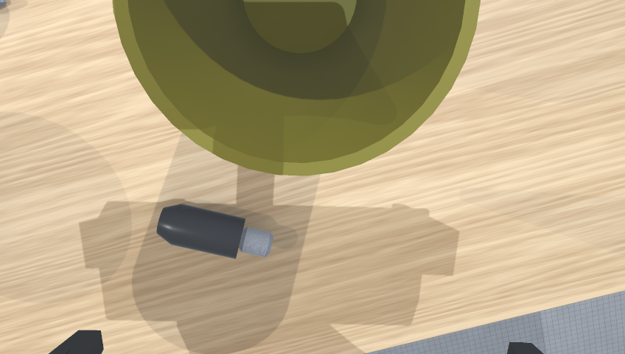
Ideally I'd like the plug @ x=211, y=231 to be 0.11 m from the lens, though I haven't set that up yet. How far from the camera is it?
0.216 m
